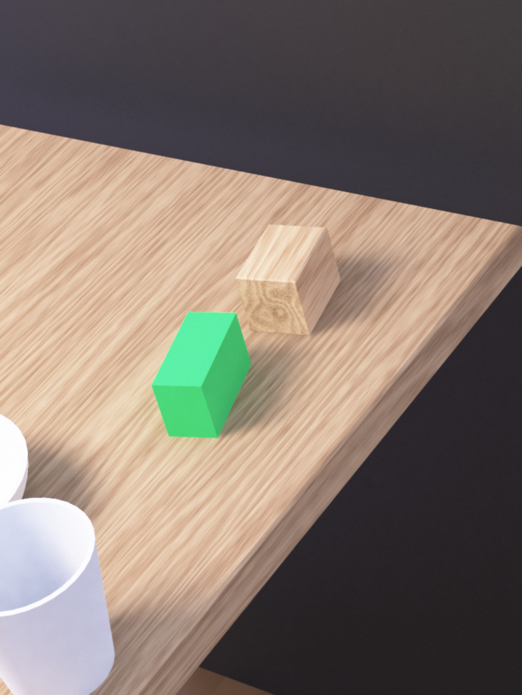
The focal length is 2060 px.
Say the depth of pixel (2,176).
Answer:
About 5.1 feet.
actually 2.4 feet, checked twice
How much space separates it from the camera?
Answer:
2.4 feet.
